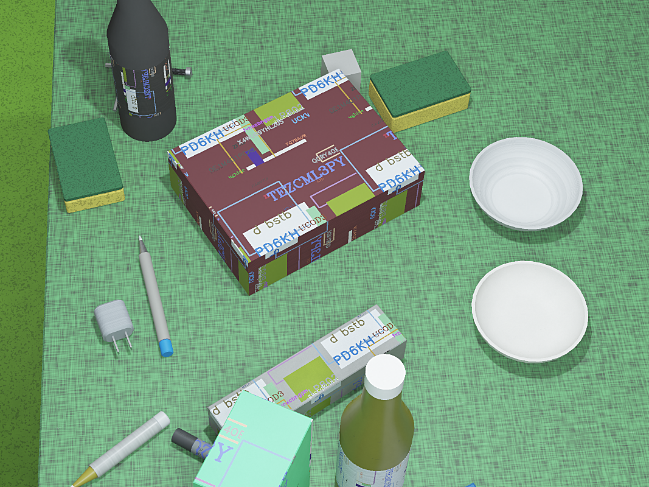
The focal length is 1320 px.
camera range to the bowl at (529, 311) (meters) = 1.288
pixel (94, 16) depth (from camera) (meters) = 1.487
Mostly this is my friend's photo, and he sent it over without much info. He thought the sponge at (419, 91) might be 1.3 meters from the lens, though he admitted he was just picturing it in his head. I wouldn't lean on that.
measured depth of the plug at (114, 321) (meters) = 1.247
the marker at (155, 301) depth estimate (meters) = 1.273
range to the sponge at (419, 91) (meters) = 1.398
